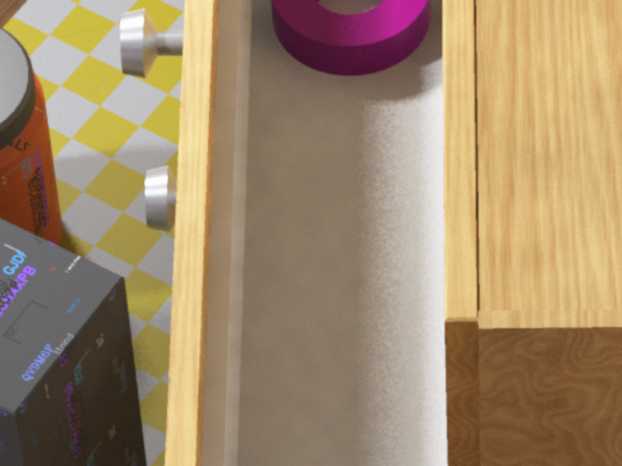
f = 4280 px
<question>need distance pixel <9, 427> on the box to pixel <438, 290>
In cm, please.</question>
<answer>Around 22 cm.</answer>
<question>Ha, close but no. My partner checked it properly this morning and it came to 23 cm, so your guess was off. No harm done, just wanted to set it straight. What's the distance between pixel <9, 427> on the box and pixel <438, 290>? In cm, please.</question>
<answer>23 cm.</answer>
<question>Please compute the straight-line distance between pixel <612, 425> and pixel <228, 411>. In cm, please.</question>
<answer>Around 18 cm.</answer>
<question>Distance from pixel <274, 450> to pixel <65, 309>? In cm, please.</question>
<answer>Around 13 cm.</answer>
